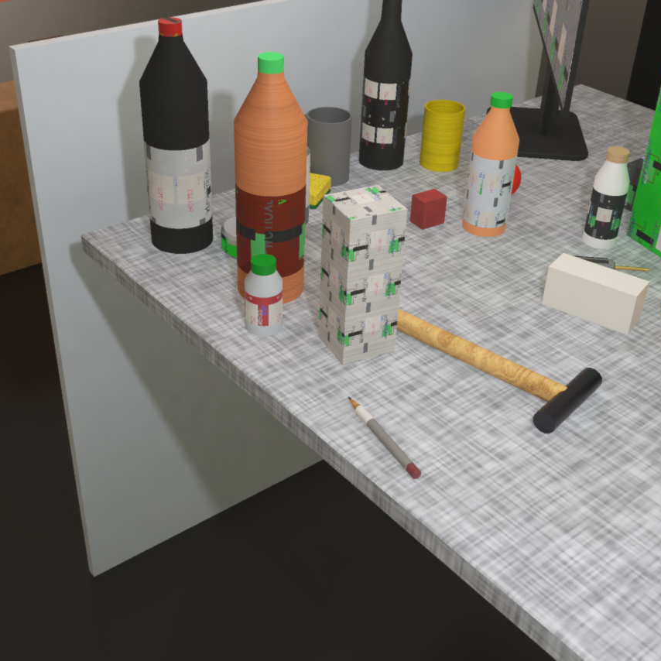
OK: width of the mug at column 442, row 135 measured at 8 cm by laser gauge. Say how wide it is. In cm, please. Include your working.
Physical size ≈ 8.0 cm (from the question)
Answer: 8.0 cm
